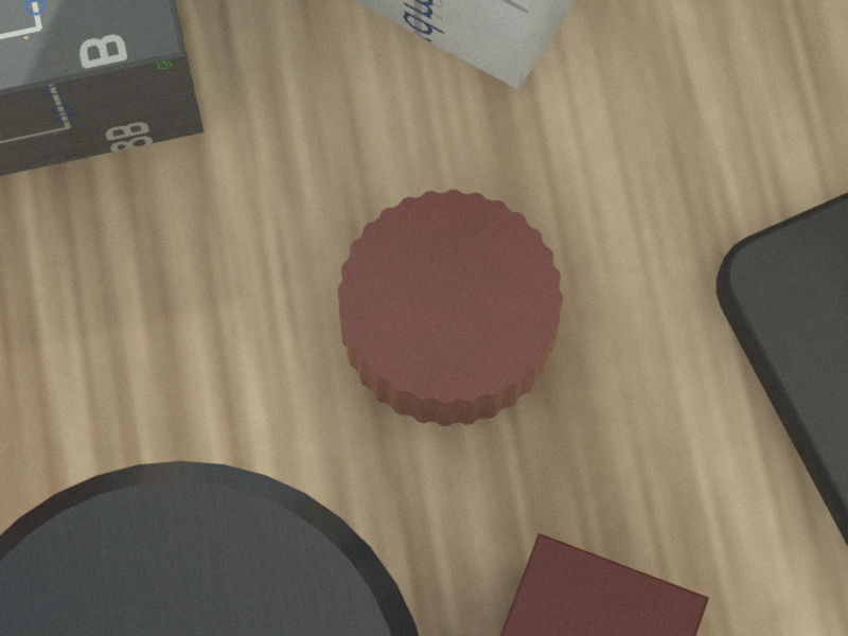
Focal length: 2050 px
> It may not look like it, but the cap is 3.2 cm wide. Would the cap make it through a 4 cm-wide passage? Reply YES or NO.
YES
